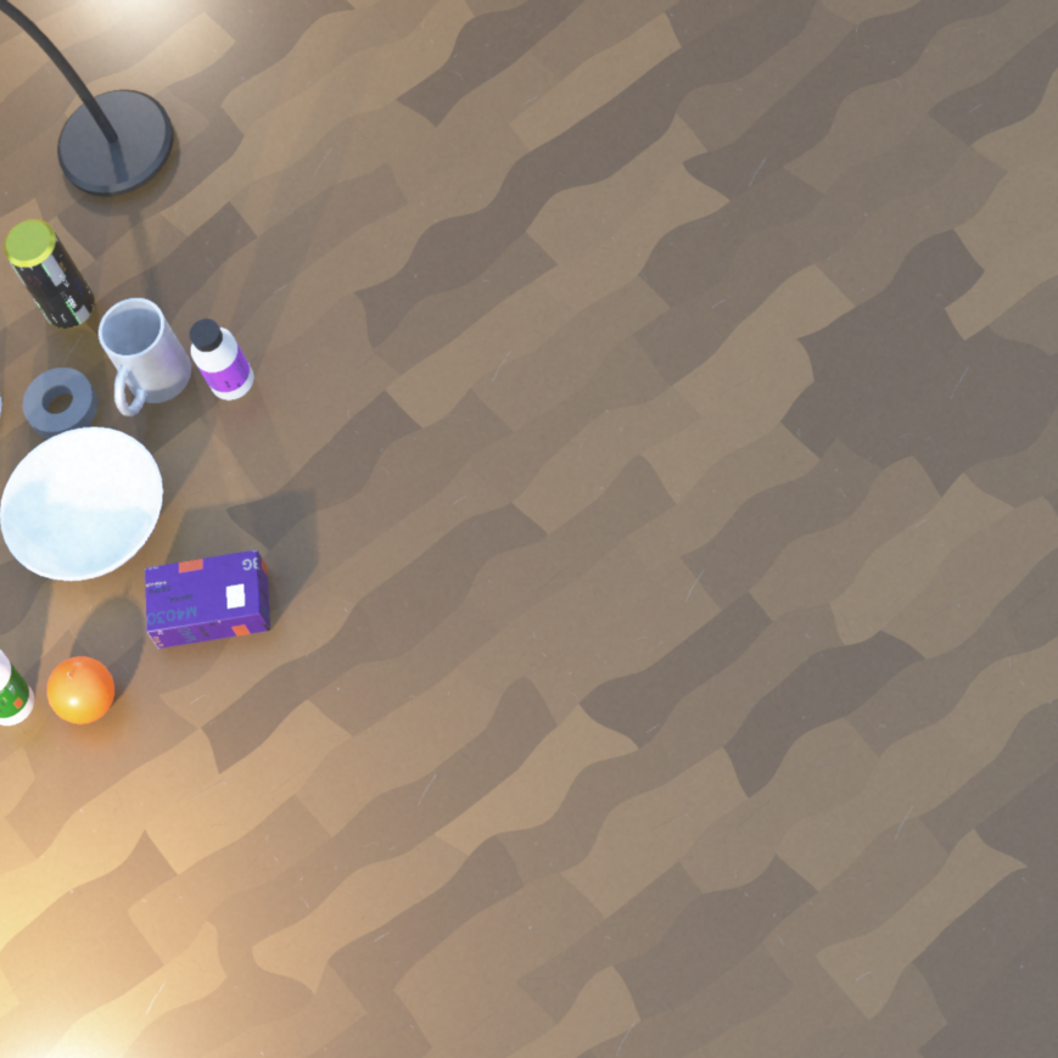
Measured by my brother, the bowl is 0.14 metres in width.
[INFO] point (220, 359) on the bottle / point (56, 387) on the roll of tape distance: 0.18 metres.
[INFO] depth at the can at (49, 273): 3.71 metres.
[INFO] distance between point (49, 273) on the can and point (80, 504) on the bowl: 0.21 metres.
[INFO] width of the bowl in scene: 0.14 metres.
